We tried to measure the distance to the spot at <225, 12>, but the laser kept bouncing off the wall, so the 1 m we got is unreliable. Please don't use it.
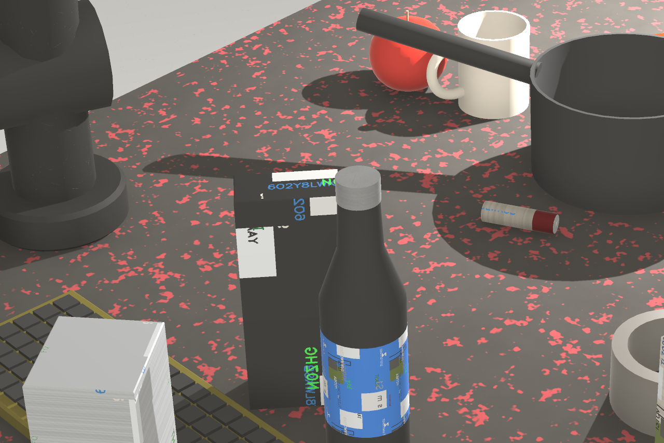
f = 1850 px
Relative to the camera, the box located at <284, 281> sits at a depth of 1.33 m.
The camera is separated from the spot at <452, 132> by 1.74 m.
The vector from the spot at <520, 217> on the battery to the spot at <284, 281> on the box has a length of 0.32 m.
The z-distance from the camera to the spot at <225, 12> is 4.23 m.
